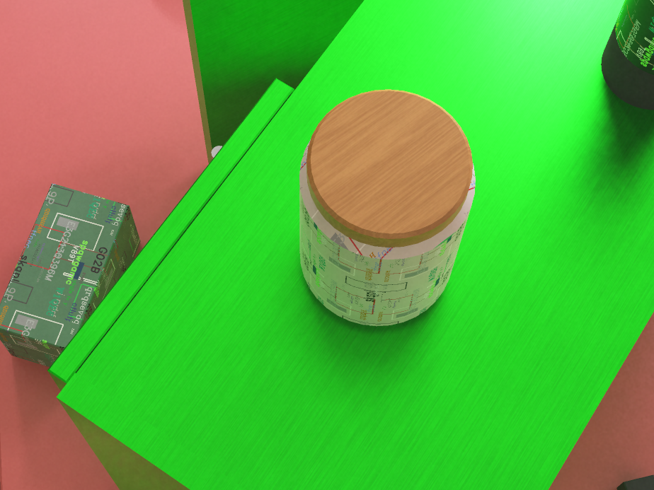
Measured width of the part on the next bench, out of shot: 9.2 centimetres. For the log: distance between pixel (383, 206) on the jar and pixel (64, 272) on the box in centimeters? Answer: about 42.4 centimetres
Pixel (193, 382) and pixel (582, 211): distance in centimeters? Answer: about 25.3 centimetres
